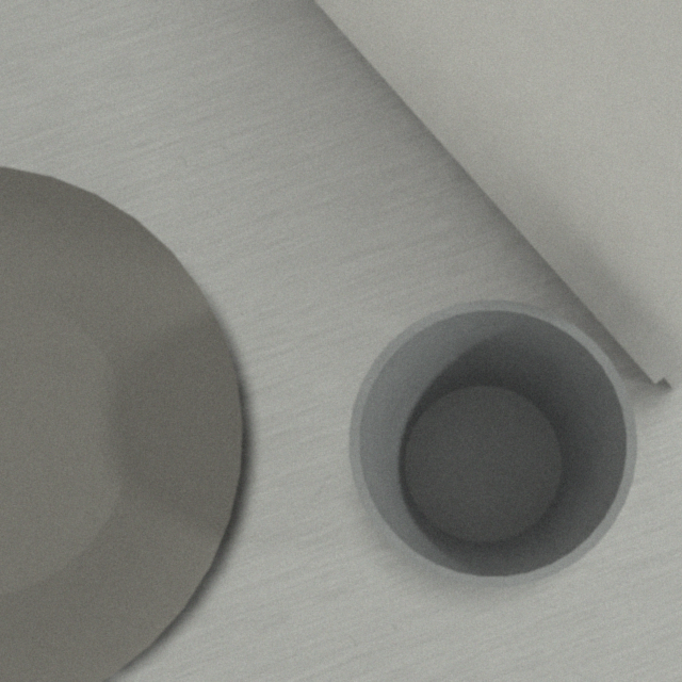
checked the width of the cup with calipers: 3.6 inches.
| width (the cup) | 3.6 inches |
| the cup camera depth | 26.4 inches |
